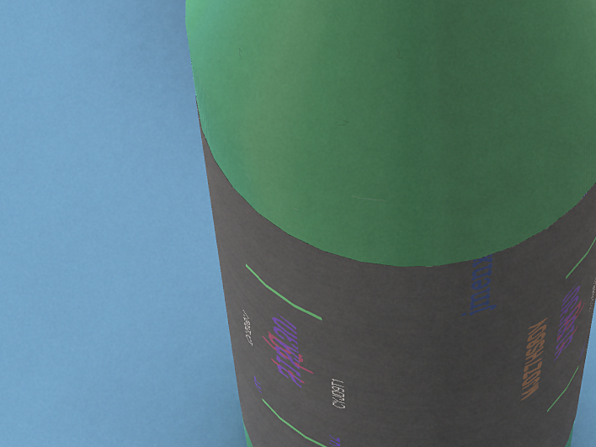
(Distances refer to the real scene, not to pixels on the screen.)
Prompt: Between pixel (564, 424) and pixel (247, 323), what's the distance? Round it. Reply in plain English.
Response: Around 0.07 metres, point to point.

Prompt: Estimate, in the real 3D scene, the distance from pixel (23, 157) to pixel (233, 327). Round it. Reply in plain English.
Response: I get 0.11 metres.

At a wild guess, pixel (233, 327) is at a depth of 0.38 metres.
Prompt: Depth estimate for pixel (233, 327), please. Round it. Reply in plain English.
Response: 0.39 metres, roughly.

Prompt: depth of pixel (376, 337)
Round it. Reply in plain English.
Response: Pixel (376, 337) sits about 0.35 metres away.

